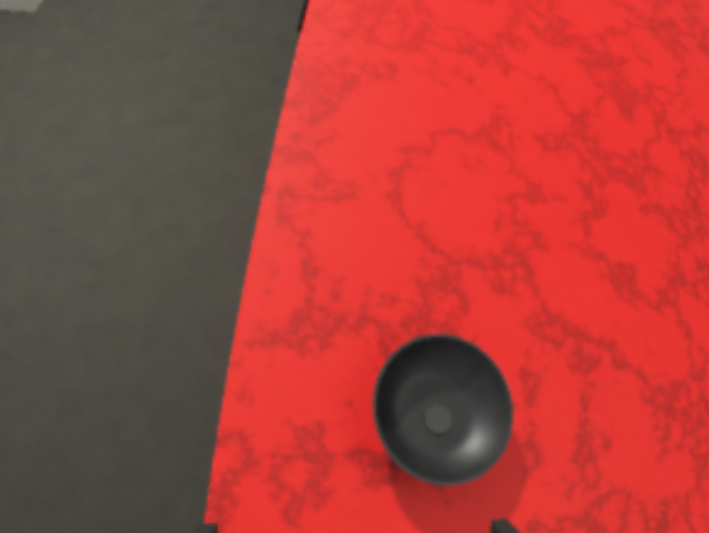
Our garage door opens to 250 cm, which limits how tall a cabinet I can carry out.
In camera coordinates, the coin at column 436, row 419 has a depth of 42.1 cm.
